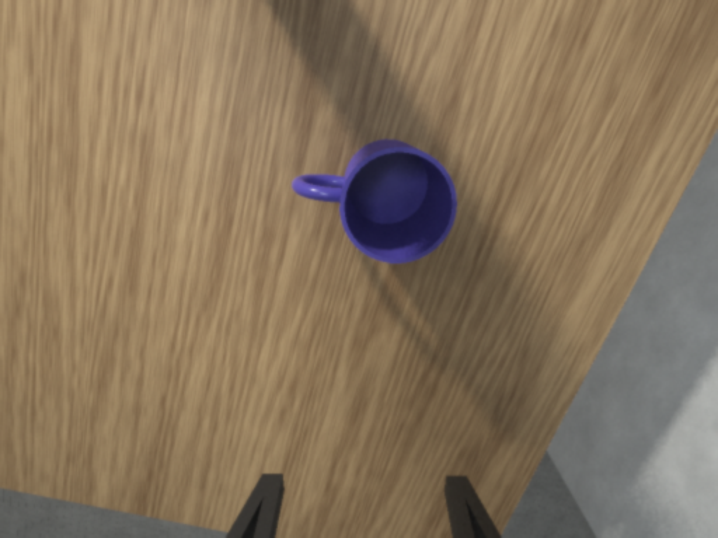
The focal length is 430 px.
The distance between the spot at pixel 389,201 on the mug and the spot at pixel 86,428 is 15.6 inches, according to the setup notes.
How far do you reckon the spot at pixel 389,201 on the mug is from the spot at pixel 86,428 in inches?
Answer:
No need to estimate: it's 15.6 inches.
